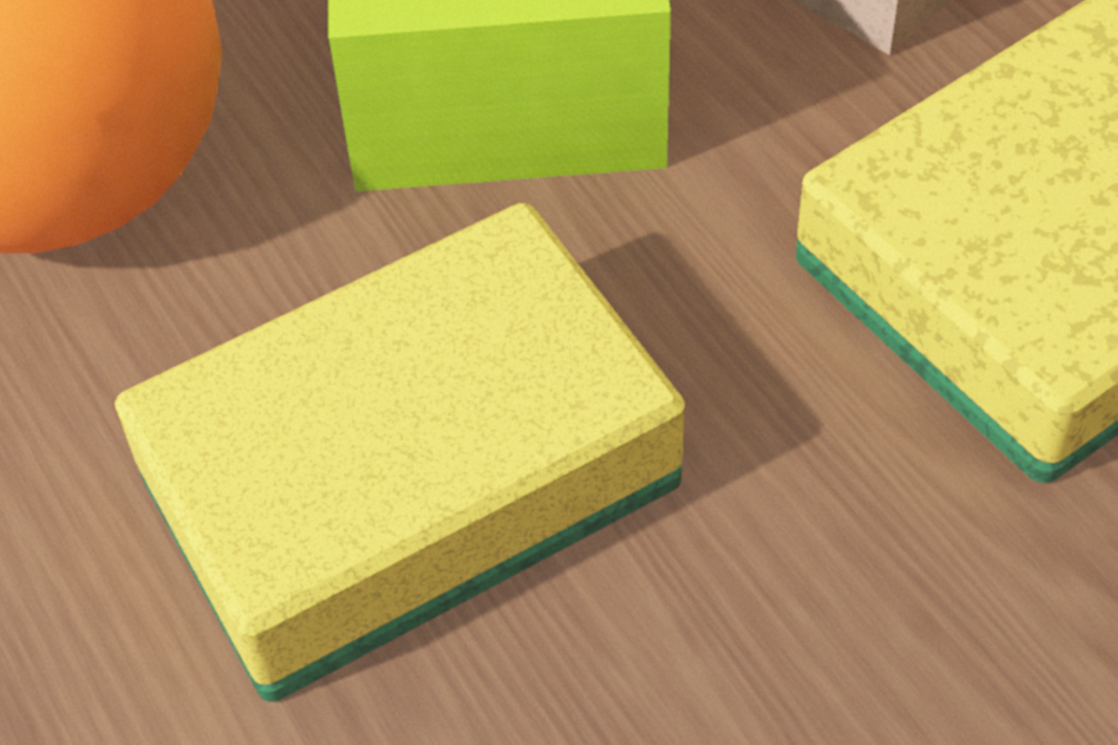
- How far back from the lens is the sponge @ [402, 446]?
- 34.1 cm
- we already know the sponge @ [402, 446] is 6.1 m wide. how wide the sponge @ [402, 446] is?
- About 6.1 cm, going by the photo. Is 6.1 m a typo?
